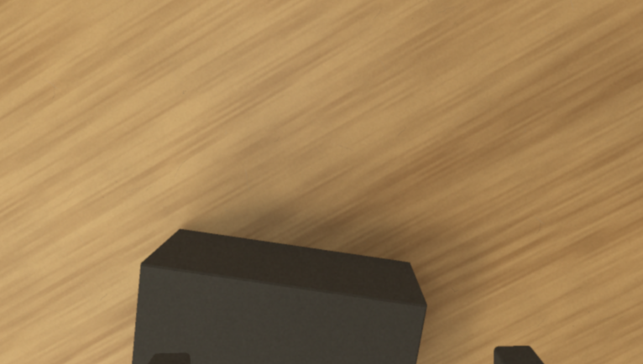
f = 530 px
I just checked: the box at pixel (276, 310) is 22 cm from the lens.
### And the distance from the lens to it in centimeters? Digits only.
22

